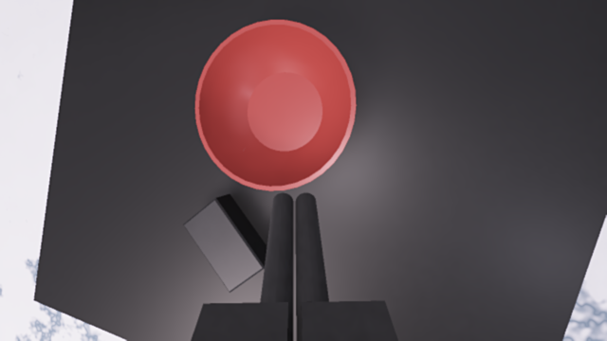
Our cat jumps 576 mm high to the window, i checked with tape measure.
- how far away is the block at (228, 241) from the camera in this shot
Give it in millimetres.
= 241
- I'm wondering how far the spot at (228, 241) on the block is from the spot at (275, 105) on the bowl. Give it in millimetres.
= 109
